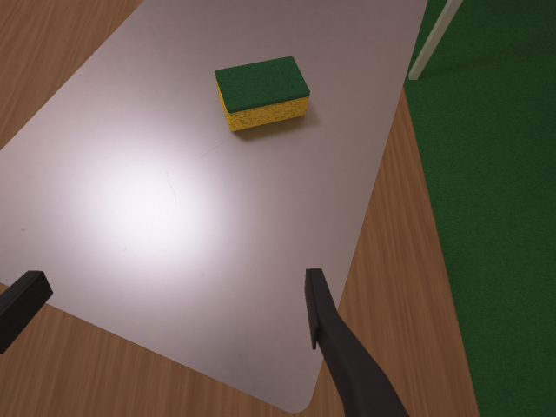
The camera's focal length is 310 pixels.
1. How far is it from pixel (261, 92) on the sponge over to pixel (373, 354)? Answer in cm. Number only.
27.2
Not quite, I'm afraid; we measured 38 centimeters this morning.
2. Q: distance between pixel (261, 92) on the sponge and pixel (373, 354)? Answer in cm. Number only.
38
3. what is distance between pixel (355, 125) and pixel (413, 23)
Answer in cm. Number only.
30.4
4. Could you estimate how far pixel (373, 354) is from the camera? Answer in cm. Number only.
36.3
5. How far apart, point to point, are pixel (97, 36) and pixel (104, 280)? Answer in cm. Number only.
45.2
